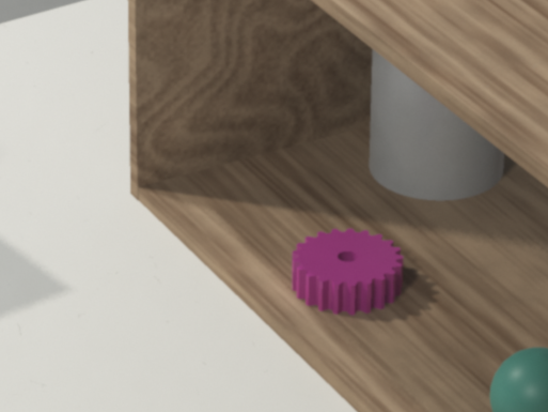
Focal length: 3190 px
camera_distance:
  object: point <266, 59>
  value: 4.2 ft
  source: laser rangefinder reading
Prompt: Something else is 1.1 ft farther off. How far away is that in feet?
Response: 5.3 ft

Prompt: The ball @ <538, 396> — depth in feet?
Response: 3.6 ft

